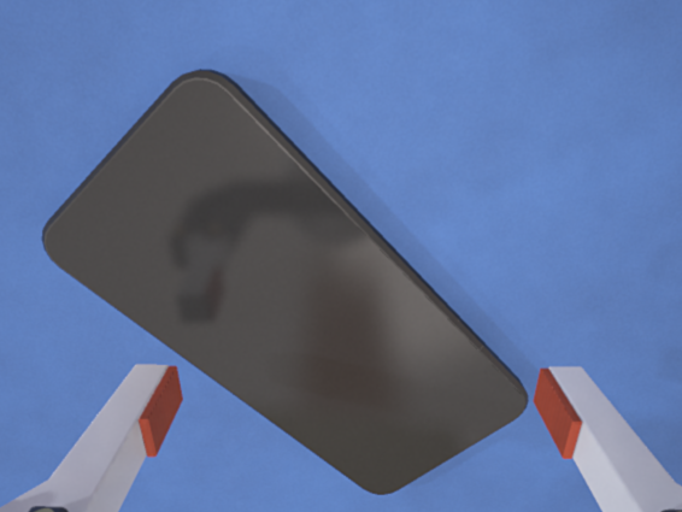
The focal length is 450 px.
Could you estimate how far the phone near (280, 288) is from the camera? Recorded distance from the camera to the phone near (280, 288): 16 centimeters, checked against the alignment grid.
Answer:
16 centimeters.
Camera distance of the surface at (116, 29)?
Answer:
13.1 centimeters.
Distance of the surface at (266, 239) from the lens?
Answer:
15.1 centimeters.
